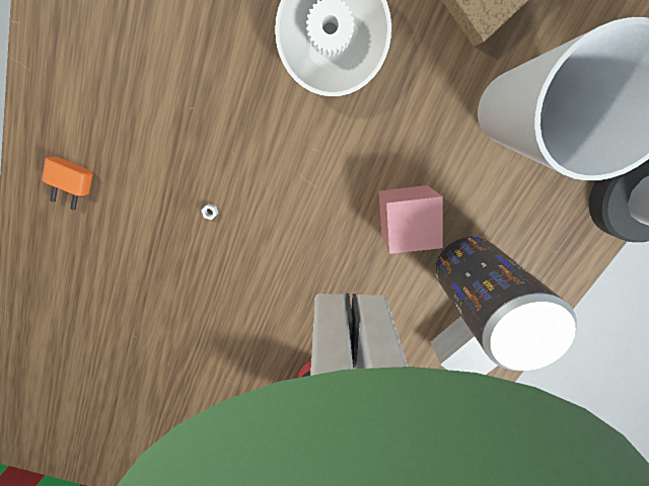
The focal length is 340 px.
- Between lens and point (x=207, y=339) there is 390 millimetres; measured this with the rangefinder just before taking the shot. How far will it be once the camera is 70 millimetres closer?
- 320 millimetres
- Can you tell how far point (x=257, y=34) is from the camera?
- around 278 millimetres
